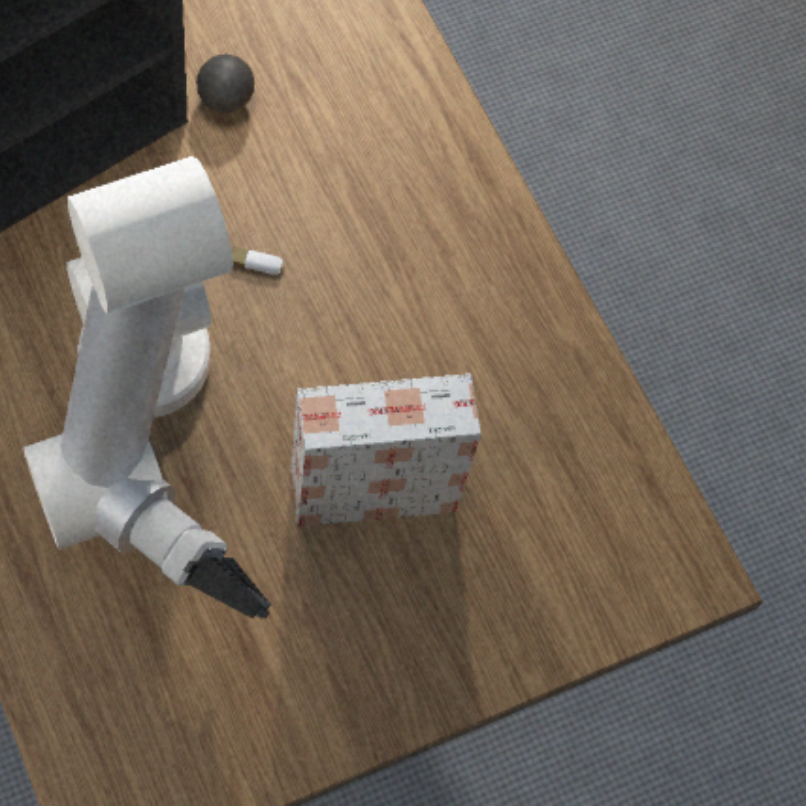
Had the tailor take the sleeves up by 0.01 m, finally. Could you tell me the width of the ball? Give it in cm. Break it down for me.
Distance from the camera ≈ 202.8 cm
Edge pixels: (196, 83), (253, 83)
Apparent span = 253 - 196 = 57 px
Focal length ≈ 1800 px
Actual span = distance from the camera * apparent span / focal length = 202.8 * 57 / 1800 = 6.4 cm
